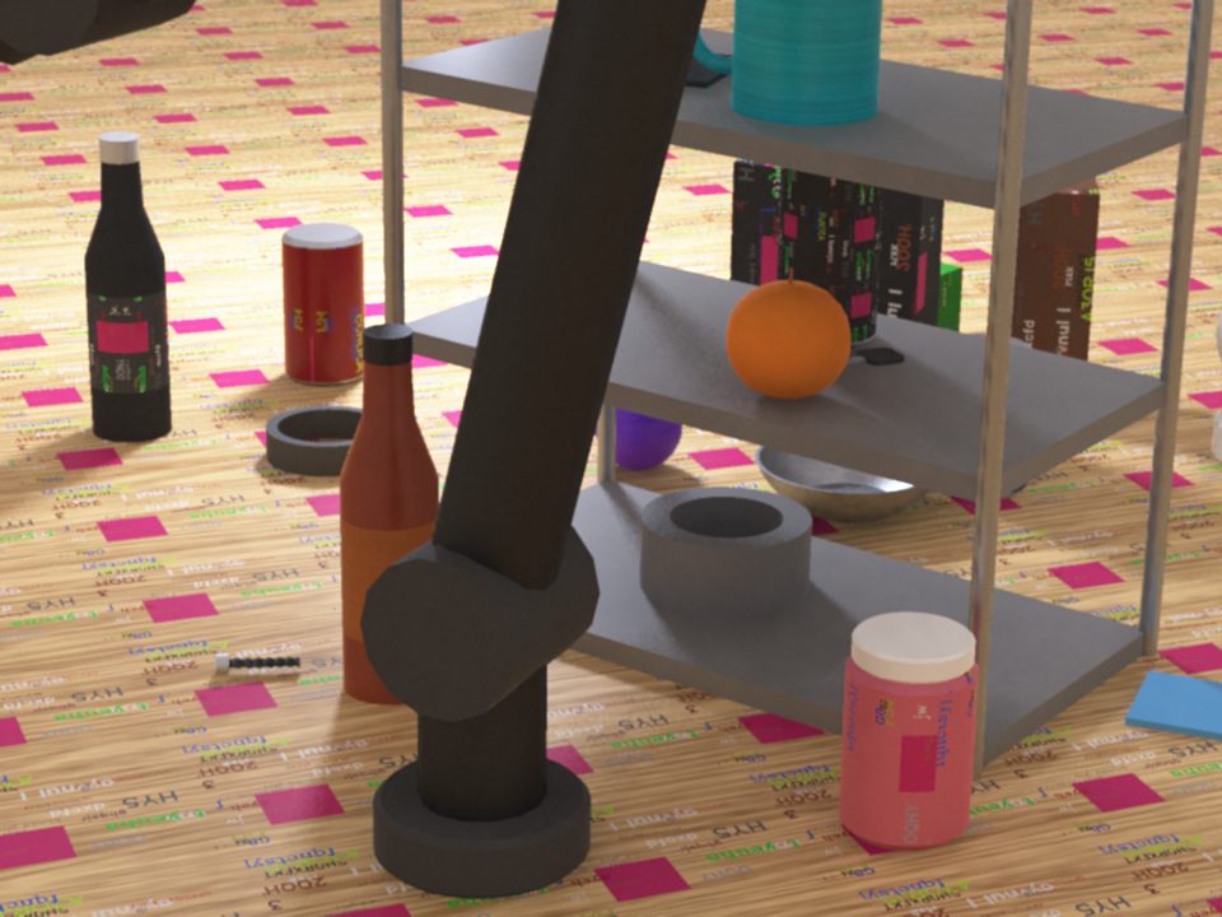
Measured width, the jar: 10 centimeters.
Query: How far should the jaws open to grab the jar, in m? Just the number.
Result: 0.1
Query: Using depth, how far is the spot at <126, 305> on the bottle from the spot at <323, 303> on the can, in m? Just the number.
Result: 0.26
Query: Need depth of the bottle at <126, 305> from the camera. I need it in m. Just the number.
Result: 2.91
